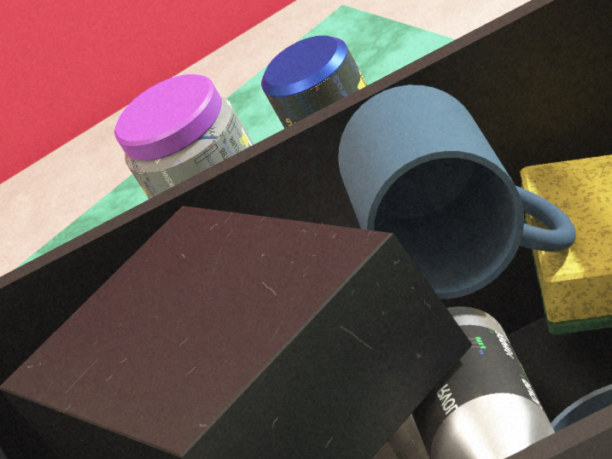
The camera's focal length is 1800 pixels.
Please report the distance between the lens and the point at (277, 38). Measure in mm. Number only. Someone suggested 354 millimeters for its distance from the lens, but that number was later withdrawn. 3390
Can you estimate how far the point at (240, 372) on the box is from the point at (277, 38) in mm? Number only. 2724
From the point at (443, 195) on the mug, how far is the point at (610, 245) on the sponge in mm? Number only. 89
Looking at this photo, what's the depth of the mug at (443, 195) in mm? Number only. 860
